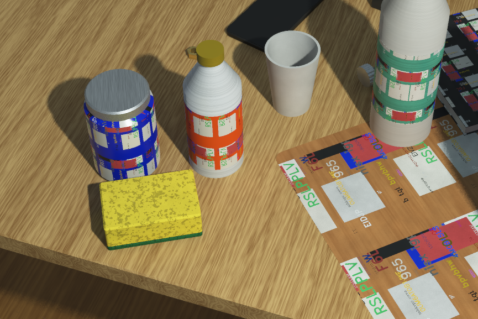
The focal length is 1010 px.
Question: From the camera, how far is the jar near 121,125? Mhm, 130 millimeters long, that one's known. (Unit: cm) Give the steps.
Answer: Physical size ≈ 13.0 cm (given)
Endpoints: (113, 70), (129, 177)
Size in pixels = √((129 - 113)² + (177 - 70)²) = 108 px
Depth = focal length × physical size / size in pixels = 1010 × 13.0 / 108 = 121.6 cm
